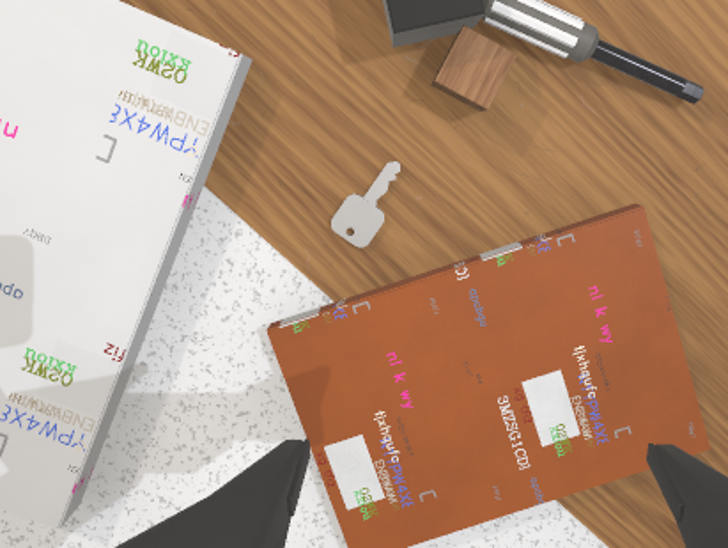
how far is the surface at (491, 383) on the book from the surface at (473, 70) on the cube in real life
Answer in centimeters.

Approx. 15 cm

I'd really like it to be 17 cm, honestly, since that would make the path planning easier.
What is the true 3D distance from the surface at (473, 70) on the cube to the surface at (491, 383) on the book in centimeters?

Approx. 15 cm

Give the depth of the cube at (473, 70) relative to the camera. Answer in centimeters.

Approx. 26.5 cm

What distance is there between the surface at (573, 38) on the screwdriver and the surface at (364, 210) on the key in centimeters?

Approx. 12.4 cm

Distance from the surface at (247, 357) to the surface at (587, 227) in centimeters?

Approx. 18 cm

